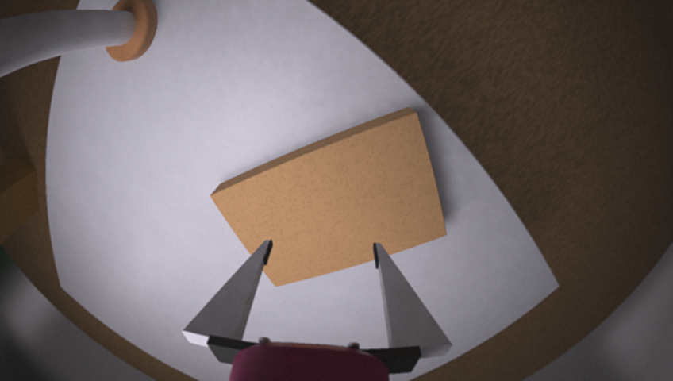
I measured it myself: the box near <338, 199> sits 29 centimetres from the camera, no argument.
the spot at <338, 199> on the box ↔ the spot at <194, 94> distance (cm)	21
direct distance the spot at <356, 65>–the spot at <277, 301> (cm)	39
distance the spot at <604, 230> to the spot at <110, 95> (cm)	242
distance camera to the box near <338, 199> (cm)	29
